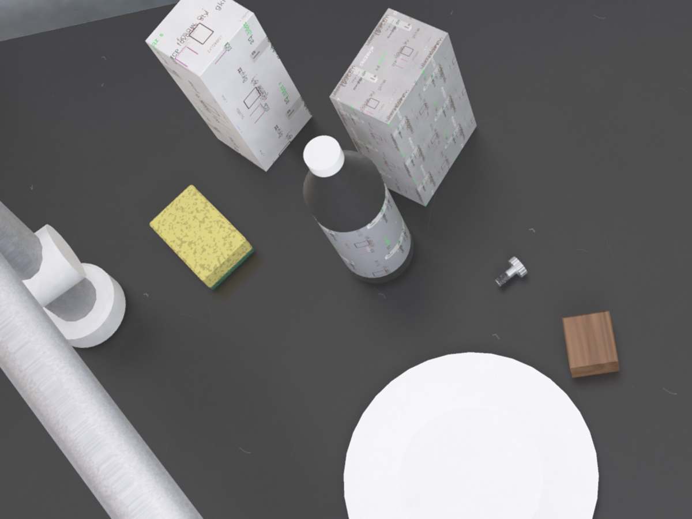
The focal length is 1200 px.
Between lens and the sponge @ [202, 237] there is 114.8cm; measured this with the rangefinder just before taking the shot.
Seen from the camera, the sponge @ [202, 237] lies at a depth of 114.8cm.
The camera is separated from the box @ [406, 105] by 99.7cm.
